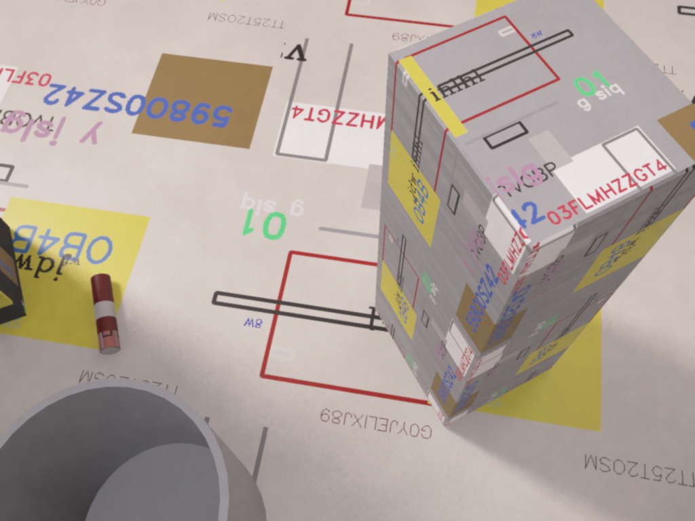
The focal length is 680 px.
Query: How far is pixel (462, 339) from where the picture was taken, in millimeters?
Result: 248
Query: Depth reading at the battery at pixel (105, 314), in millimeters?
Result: 357
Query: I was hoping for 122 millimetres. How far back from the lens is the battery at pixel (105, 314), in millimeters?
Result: 357
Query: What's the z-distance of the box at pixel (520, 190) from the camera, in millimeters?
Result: 173
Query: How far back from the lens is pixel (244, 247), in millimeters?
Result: 385
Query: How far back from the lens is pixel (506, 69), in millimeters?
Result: 190
